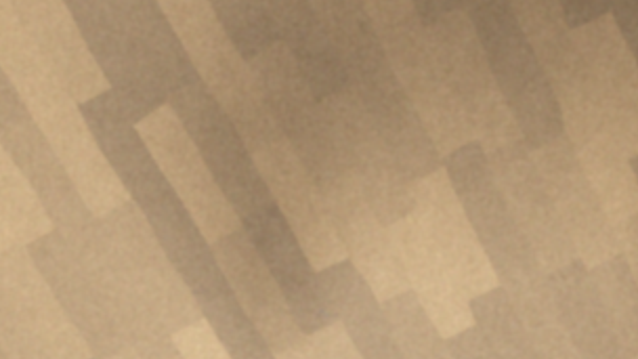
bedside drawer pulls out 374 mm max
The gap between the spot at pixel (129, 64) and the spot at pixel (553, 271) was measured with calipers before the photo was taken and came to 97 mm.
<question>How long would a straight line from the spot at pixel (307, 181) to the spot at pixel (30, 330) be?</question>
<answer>69 mm</answer>
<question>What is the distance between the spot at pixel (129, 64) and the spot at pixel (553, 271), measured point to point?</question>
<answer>97 mm</answer>
